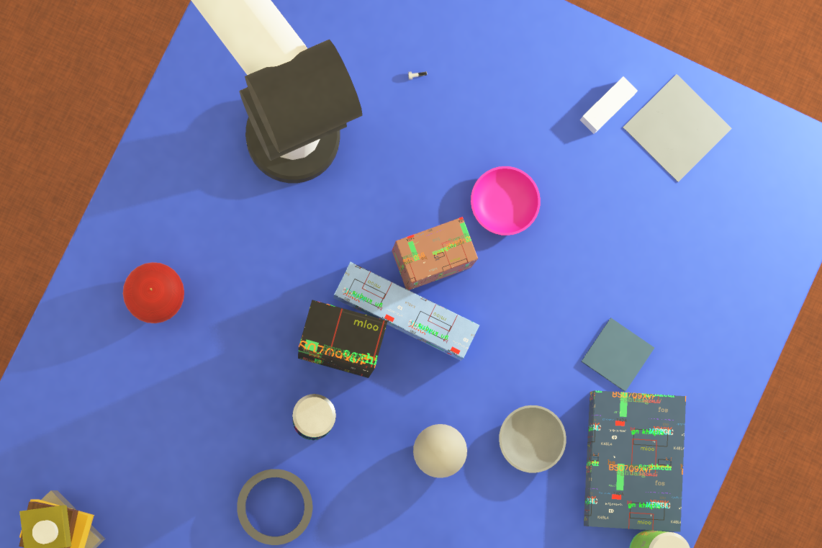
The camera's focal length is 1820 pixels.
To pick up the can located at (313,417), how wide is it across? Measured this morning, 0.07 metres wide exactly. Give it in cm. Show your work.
Physical size = 7.0 cm (given)
So the width is 7.0 cm.
